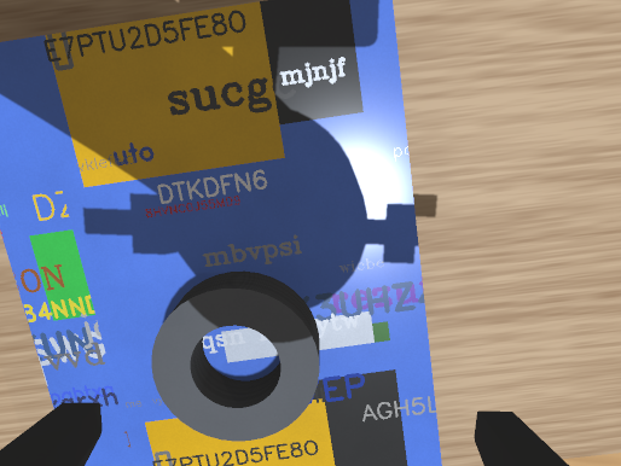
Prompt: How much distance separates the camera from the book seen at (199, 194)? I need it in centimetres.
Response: 18 centimetres

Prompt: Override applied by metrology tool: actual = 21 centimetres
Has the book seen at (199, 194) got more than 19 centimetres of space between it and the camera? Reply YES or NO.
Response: YES

